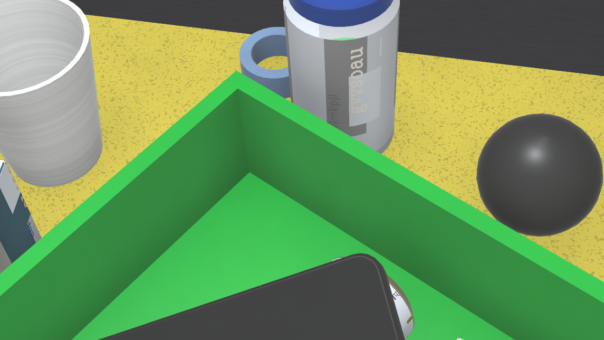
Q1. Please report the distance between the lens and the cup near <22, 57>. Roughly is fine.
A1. 22 in.

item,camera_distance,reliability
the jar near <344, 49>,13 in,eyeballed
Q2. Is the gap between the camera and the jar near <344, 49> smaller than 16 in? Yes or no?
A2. No.

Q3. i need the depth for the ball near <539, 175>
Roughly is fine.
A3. 19 in.

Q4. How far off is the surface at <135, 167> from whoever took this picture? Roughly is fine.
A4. 19 in.

